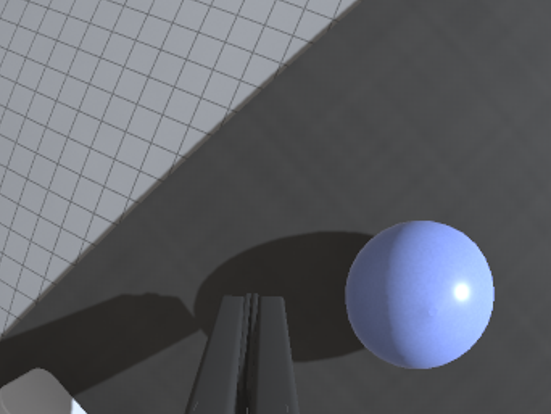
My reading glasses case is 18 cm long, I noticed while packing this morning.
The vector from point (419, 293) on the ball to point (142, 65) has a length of 11 cm.
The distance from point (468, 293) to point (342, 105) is 7 cm.
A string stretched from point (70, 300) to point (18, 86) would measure 8 cm.
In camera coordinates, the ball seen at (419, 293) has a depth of 12 cm.
